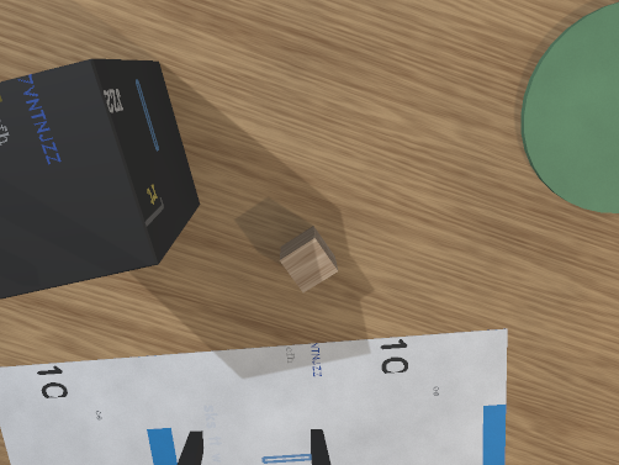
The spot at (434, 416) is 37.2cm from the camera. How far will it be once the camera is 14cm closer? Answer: 23.2cm
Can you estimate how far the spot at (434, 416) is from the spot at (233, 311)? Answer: 15.6cm
